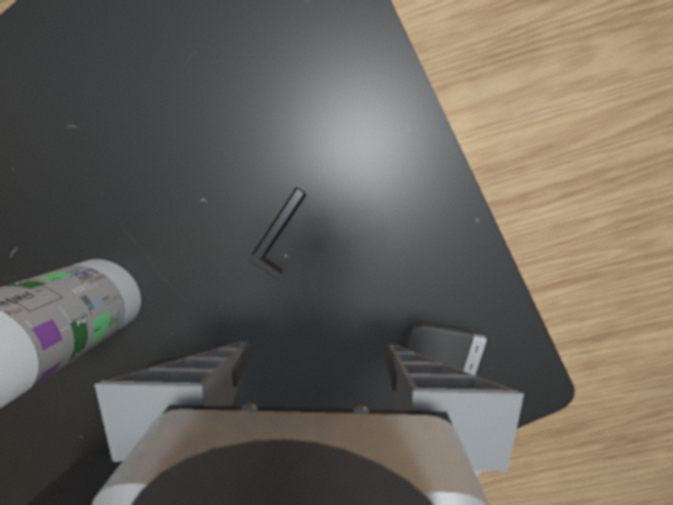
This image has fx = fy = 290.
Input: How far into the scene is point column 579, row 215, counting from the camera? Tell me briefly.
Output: 0.185 m from the camera.
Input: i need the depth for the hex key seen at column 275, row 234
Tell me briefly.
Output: Around 0.186 m.
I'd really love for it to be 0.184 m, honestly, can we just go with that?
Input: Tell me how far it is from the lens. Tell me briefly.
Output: 0.186 m or so.
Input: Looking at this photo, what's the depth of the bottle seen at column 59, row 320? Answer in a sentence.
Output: I'd say 0.15 m.
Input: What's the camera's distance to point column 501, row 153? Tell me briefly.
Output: 0.177 m from the camera.
